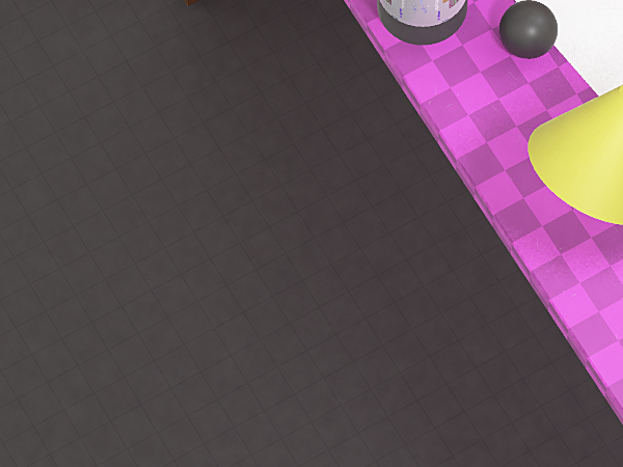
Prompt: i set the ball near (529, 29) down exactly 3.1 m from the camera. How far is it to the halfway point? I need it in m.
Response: 1.55 m

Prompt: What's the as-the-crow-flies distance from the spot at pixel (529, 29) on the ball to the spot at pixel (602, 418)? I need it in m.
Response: 0.72 m

